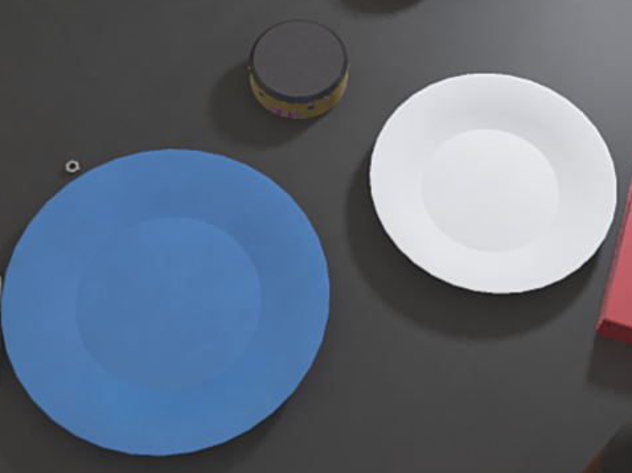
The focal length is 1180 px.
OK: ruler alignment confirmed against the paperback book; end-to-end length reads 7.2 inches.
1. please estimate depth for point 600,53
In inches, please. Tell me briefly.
About 41.4 inches.
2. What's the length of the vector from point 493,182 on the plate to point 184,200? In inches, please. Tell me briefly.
10.2 inches
